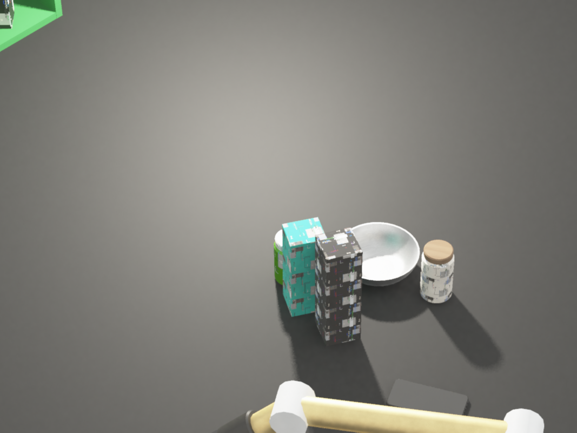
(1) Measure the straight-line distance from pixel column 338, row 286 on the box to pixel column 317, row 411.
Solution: 0.5 meters or so.
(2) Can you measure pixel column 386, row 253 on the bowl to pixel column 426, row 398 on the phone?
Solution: roughly 0.4 meters
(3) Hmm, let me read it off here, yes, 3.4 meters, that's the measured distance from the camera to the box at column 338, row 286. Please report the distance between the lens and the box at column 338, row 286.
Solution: The depth is 3.4 meters.
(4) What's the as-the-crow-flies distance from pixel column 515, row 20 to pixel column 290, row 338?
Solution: 1.1 meters
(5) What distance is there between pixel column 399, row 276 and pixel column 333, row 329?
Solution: It comes to 0.2 meters.
